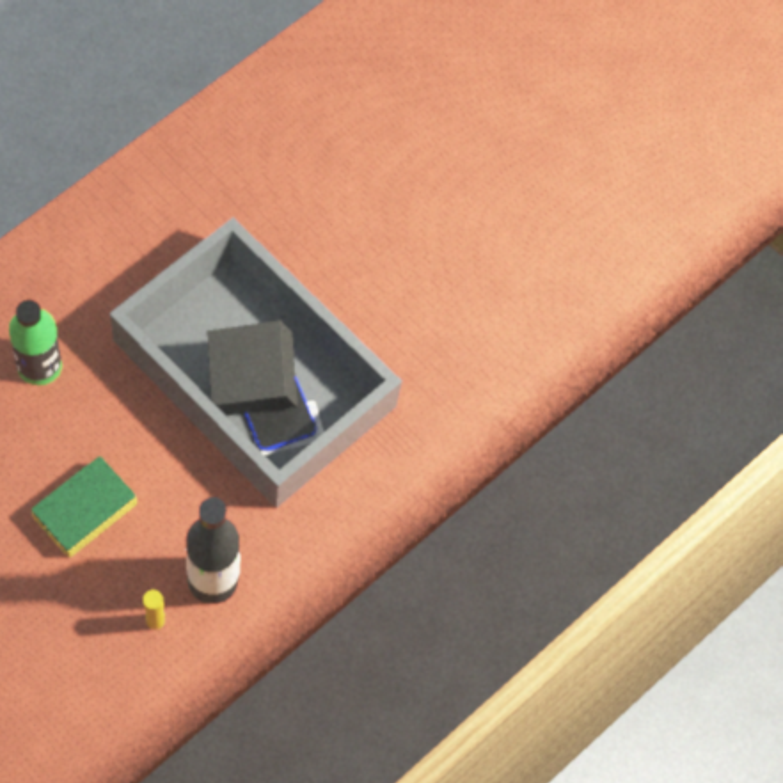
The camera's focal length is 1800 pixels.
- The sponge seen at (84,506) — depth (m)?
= 2.13
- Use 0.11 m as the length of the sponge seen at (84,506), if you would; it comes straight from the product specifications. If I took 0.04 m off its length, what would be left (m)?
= 0.07
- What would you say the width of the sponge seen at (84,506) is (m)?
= 0.08
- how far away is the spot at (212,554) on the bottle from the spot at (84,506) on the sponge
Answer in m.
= 0.23
